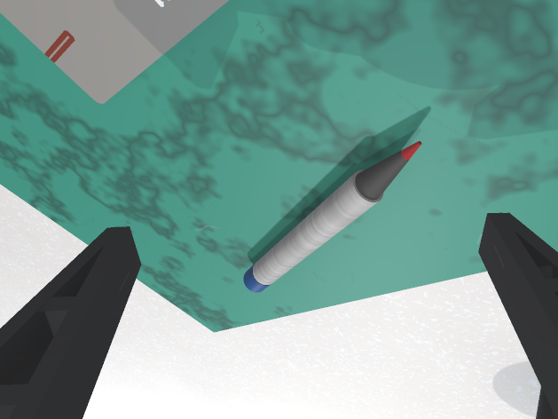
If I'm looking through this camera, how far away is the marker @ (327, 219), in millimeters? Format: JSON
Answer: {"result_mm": 167}
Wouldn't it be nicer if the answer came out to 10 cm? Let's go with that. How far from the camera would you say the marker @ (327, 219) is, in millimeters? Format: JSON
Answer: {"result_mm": 167}
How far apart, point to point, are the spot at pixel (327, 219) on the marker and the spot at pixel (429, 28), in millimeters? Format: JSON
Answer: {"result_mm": 73}
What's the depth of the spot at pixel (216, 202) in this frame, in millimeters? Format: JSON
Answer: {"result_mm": 205}
